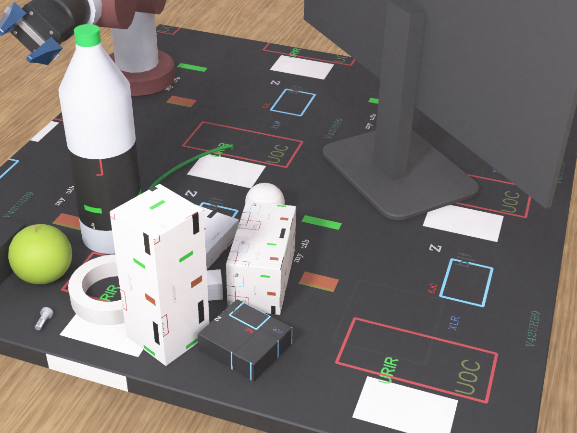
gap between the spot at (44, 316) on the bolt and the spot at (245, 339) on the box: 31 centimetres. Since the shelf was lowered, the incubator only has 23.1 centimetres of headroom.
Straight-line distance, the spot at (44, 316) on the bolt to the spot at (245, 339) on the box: 31 centimetres.
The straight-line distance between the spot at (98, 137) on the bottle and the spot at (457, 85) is 57.1 centimetres.
